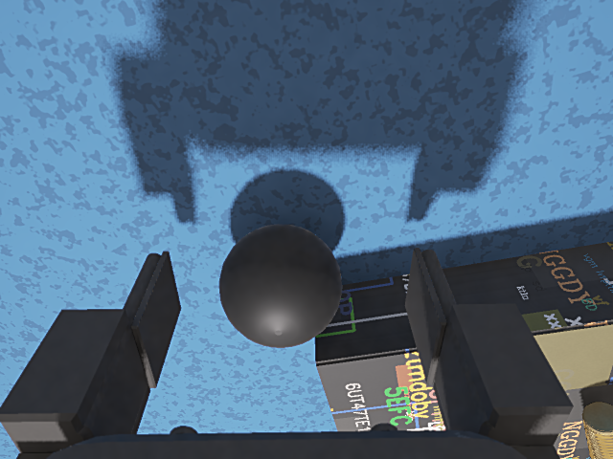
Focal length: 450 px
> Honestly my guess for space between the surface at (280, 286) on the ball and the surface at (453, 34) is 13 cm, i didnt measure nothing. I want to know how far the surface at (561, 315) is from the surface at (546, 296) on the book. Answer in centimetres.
0.8
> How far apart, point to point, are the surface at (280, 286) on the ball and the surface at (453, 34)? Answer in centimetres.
8.3
